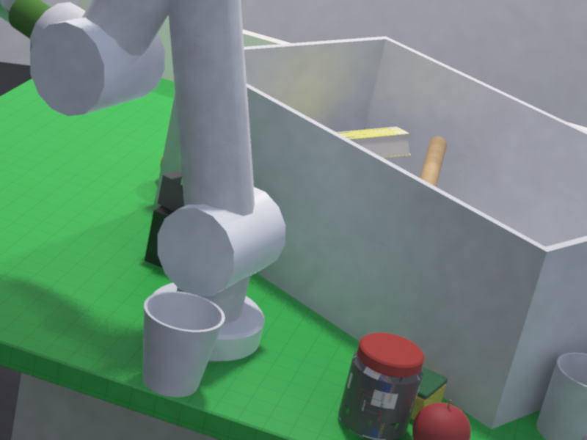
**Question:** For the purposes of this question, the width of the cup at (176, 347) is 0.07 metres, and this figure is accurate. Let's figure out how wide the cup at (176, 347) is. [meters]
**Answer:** 0.07

